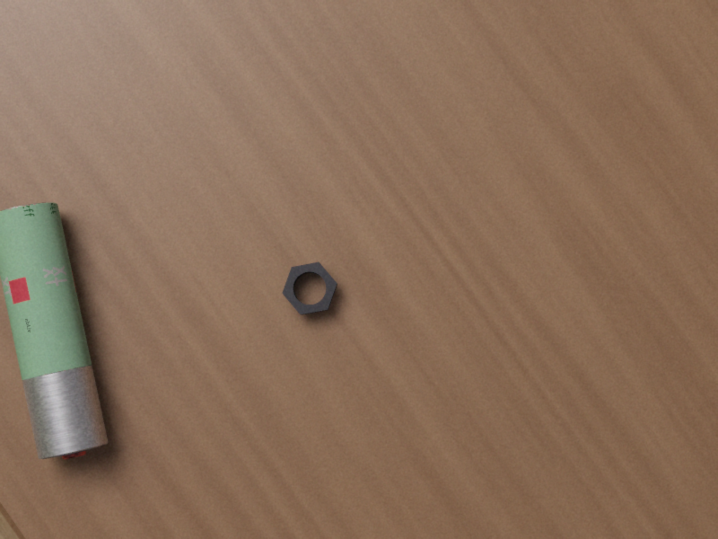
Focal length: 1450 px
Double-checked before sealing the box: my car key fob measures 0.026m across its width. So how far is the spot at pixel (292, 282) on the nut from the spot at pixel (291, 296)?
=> About 0.004m
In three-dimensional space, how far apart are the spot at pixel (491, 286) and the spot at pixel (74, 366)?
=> About 0.112m
